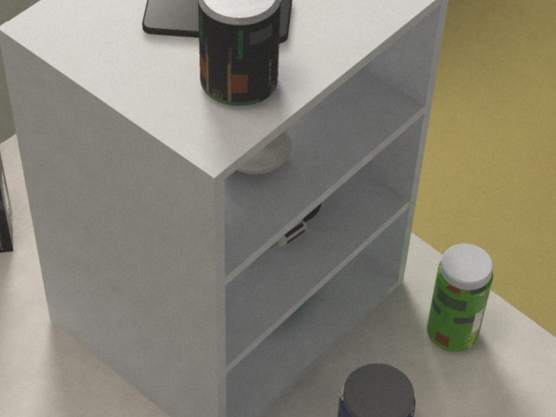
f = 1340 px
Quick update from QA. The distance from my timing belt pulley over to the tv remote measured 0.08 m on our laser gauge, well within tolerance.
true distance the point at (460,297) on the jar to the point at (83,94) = 0.55 m.
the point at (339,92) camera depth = 1.5 m.
